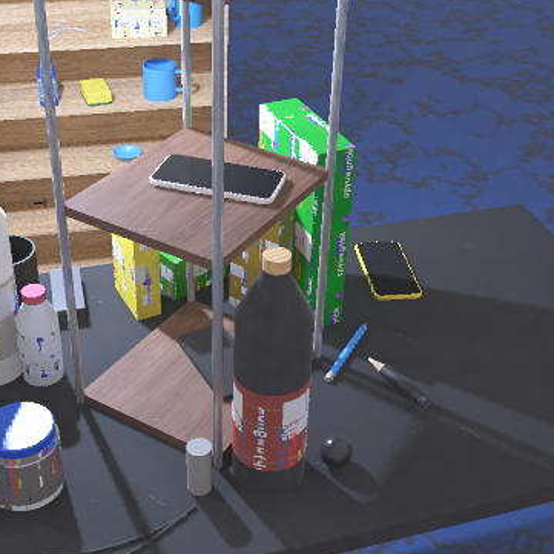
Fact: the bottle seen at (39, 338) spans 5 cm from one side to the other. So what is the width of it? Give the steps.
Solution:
Actual size ~ 5.0 cm (your figure)
No estimate is needed, so the answer is 5.0 cm.
